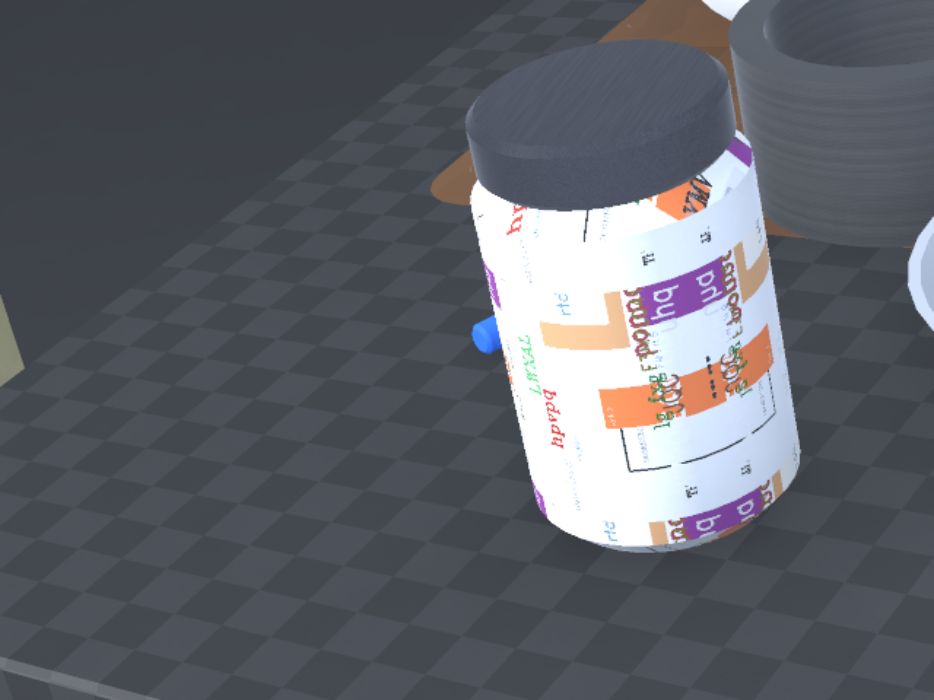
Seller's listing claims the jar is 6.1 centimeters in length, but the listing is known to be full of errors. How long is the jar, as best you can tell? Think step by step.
Distance from the camera: about 54.0 cm
Edges: (589, 46), (673, 550)
Span in the image = sqrt((673 - 589)^2 + (550 - 46)^2) = 511 px
Focal length: about 2450 px
Actual span = distance from the camera * span in the image / focal length = 54.0 * 511 / 2450 = 11.3 cm
